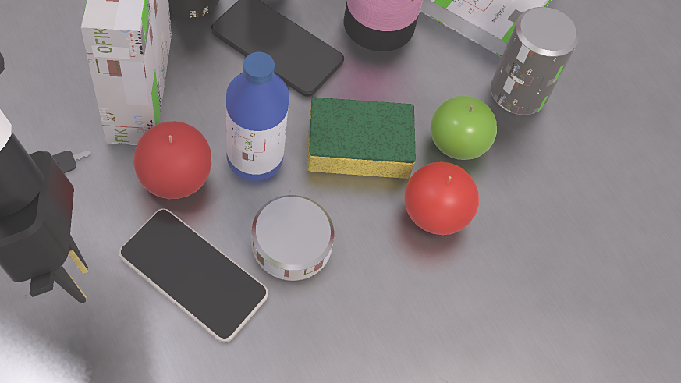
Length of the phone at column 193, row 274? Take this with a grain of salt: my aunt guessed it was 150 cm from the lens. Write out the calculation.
Distance ≈ 94.7 cm
Endpoints: (139, 228), (248, 319)
Size in the image = √((248 − 139)² + (319 − 228)²) = 142 px
Focal length ≈ 920 px
Actual size = distance × size in the image / focal length = 94.7 × 142 / 920 = 14.6 cm
